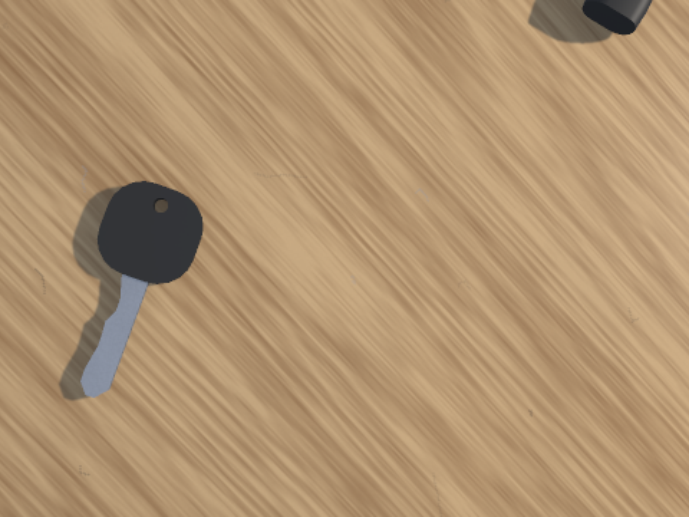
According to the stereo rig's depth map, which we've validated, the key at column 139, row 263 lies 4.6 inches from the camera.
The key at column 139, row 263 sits 4.6 inches from the camera.
